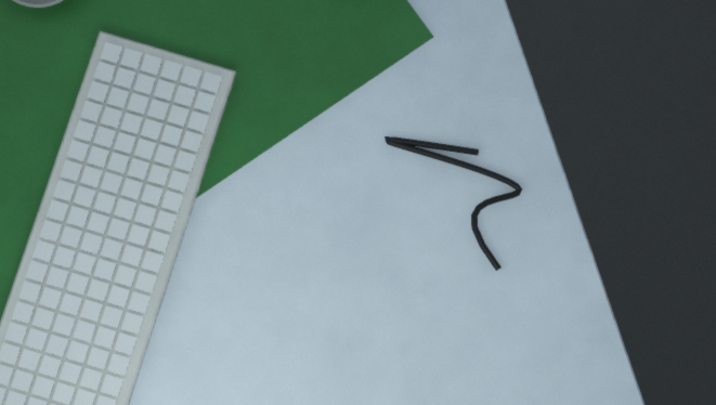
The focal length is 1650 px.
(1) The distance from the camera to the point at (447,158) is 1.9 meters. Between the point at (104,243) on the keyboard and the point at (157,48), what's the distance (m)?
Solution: 0.24 meters
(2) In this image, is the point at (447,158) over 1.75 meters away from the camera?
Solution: Yep
